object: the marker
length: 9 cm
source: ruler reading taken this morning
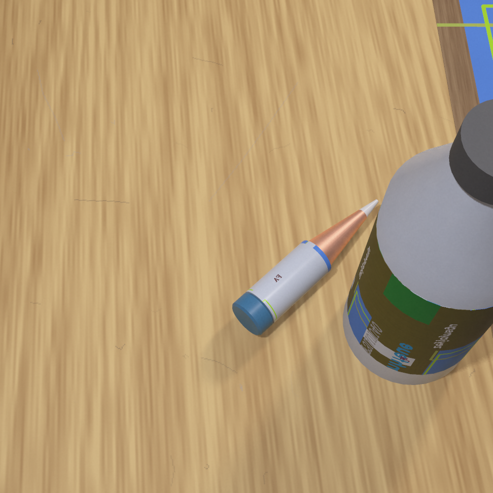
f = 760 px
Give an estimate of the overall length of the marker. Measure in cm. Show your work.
True span = 9.0 cm (your figure)
There's nothing to calculate: the length is 9.0 cm.
